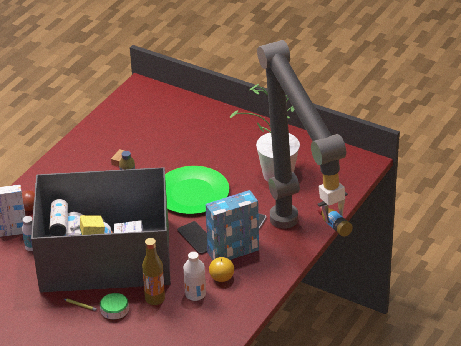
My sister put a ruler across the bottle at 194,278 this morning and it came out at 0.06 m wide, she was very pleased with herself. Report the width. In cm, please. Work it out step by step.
True size = 6.0 cm (given)
There's nothing to calculate: the width is 6.0 cm.
